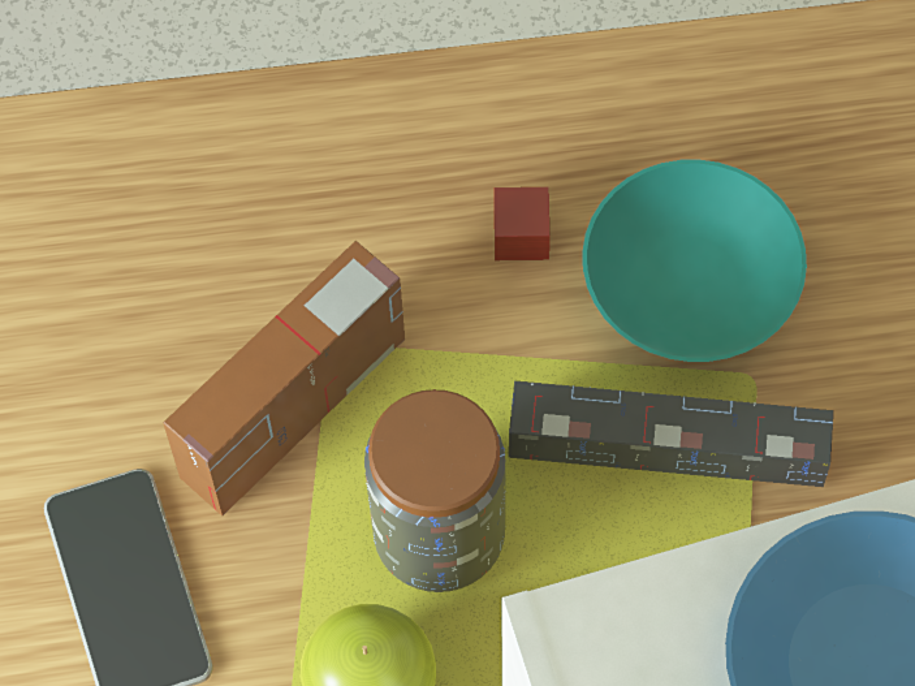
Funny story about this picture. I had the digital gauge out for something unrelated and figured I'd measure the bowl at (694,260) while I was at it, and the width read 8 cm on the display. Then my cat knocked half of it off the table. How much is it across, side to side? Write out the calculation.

Actual size = 8.0 cm, as given
No estimate is needed, so the answer is 8.0 cm.
